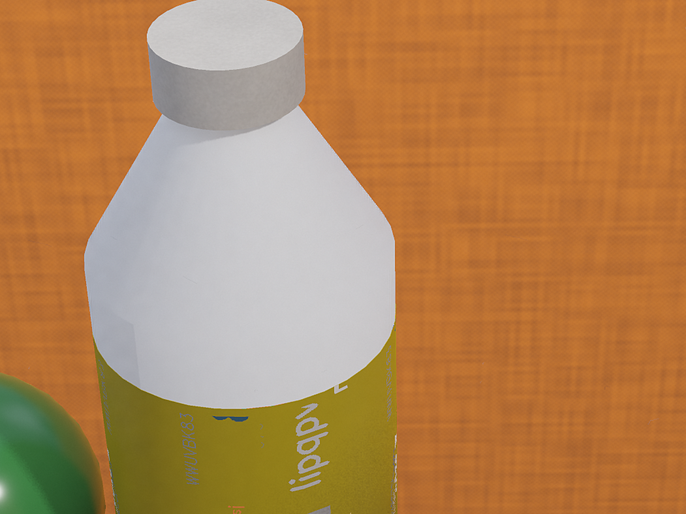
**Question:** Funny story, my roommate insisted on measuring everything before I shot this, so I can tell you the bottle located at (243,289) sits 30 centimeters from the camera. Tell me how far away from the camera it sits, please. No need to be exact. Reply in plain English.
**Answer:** Relative to the camera, the bottle located at (243,289) sits at a depth of 30 centimeters.

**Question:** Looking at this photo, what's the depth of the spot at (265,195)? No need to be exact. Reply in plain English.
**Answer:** The distance between the lens and the spot at (265,195) is 30 centimeters.

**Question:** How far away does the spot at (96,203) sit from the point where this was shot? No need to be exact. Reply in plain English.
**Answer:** The spot at (96,203) has a depth from the camera of 64 centimeters.

